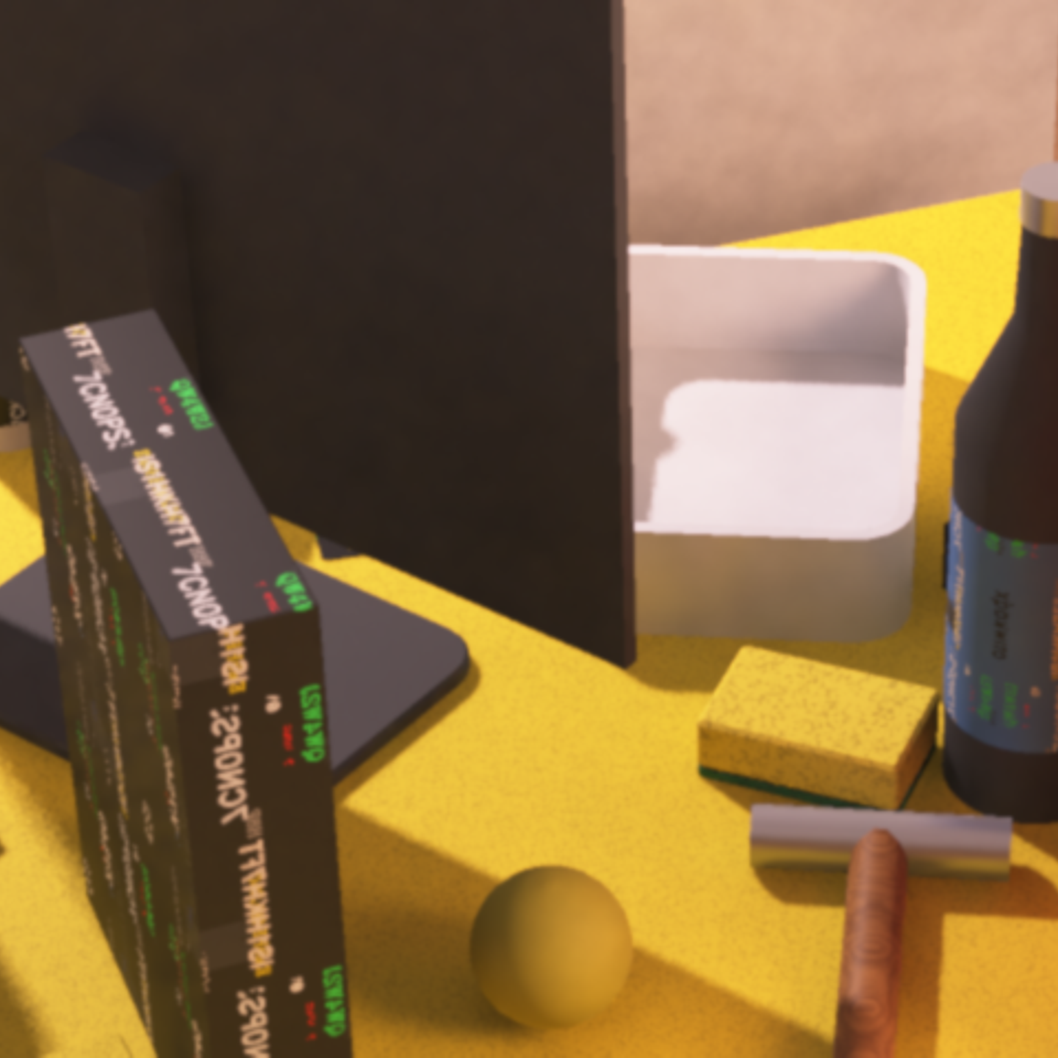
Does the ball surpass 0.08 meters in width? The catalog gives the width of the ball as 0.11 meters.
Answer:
Yes
